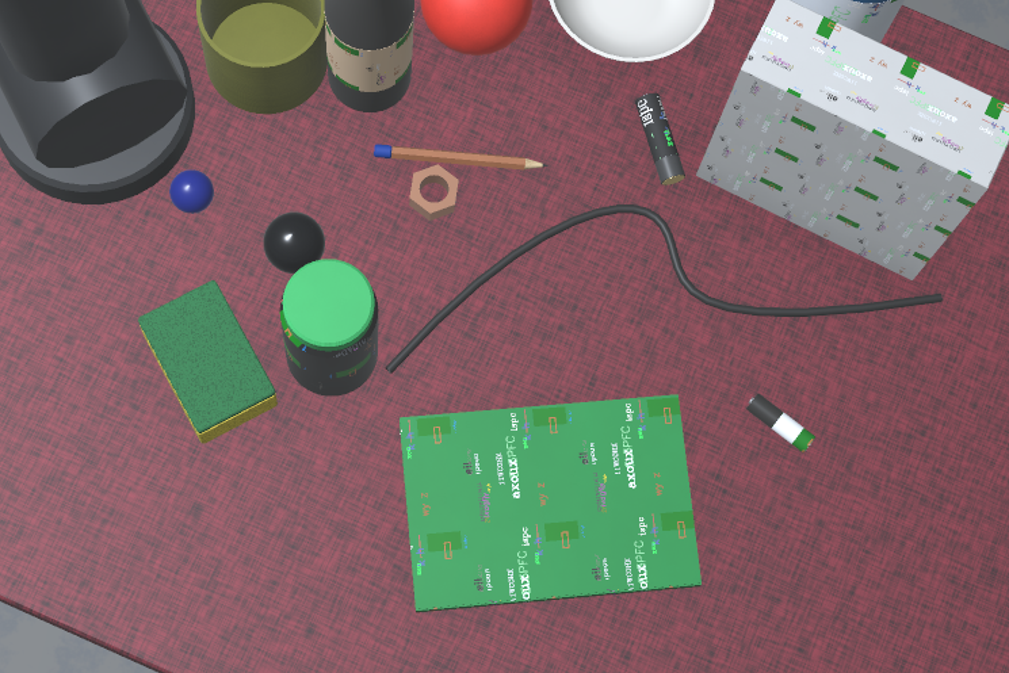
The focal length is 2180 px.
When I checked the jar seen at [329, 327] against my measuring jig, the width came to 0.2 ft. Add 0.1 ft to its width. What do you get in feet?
0.3 ft
